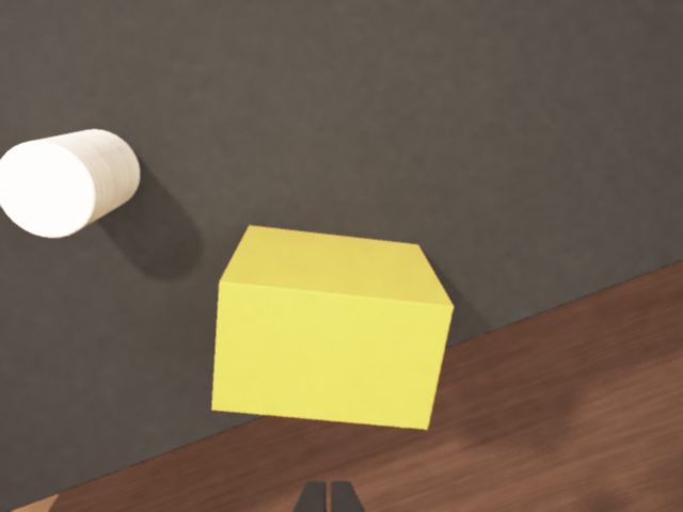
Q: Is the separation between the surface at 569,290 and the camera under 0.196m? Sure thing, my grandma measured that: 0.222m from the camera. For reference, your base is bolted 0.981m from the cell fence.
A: no
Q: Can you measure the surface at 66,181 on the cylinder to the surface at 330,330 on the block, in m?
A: 0.092m
